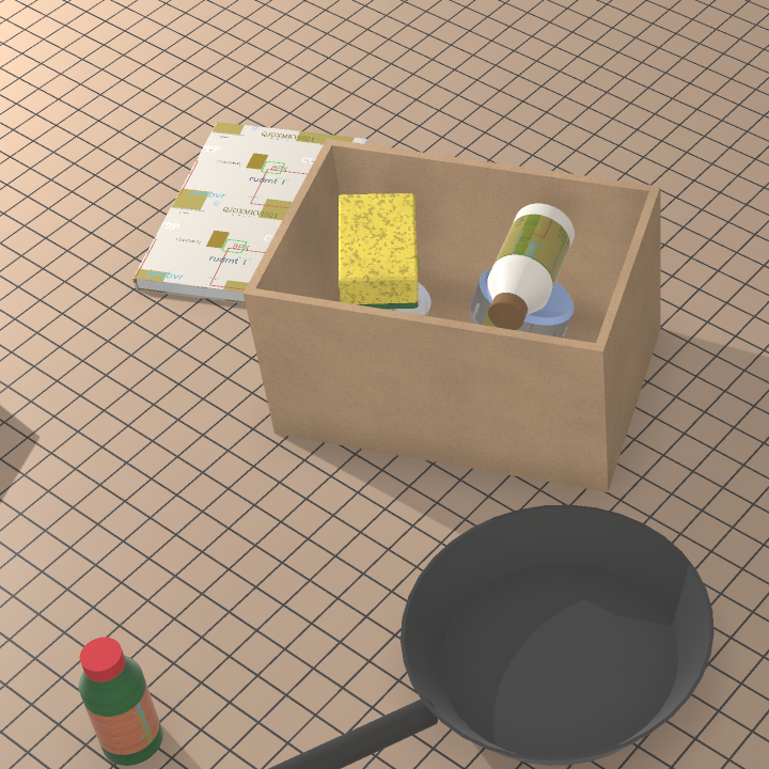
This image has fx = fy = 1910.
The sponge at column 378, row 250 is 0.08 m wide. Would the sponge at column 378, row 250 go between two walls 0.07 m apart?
Nope
